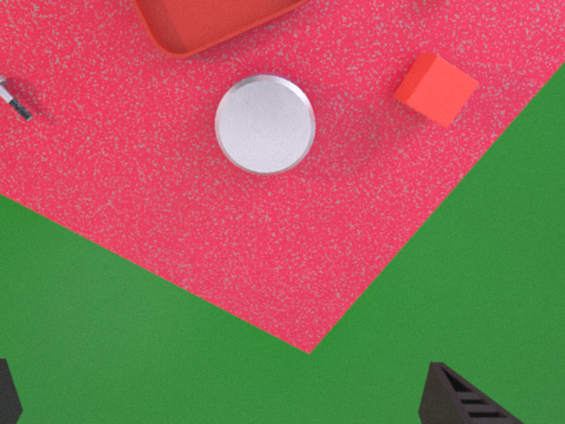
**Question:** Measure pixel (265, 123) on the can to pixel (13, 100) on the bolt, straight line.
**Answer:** 220 millimeters

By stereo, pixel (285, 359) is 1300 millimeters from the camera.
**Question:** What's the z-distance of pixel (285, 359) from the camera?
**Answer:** 1300 millimeters

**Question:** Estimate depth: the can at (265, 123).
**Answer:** 338 millimeters

